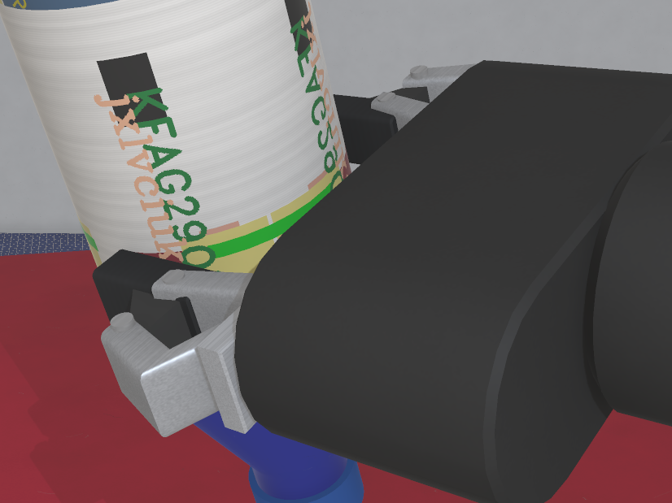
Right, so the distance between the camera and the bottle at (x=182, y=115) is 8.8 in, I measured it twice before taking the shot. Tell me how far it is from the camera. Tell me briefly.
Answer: The bottle at (x=182, y=115) is at a depth of 8.8 in.
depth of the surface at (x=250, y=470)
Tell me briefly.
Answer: The distance from the camera to the surface at (x=250, y=470) is 12.5 in.
